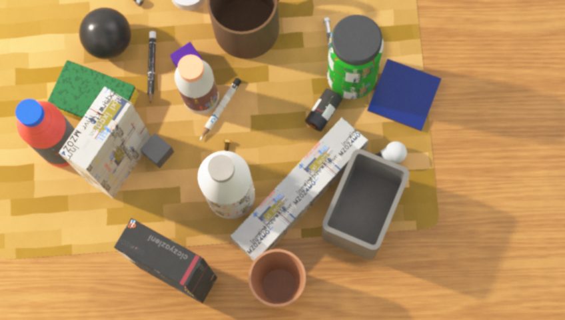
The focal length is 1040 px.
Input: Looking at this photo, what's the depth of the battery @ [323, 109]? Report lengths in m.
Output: 1.31 metres
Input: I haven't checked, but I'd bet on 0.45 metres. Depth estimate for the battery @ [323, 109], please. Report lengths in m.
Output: 1.31 metres
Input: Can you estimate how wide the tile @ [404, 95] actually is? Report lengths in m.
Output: 0.07 metres
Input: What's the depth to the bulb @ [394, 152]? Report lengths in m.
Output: 1.3 metres
